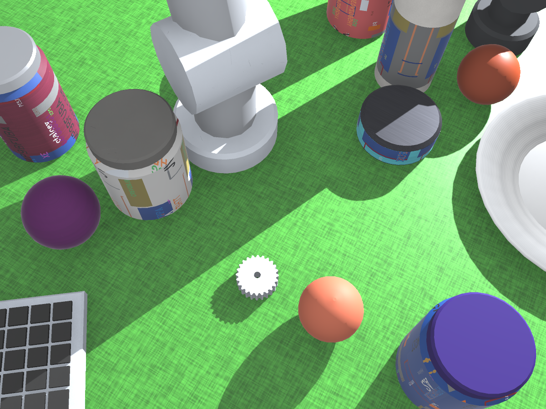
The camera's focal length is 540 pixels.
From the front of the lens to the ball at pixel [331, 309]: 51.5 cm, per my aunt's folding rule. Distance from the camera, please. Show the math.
Distance ≈ 51.5 cm (from the question)
So the depth is 51.5 cm.
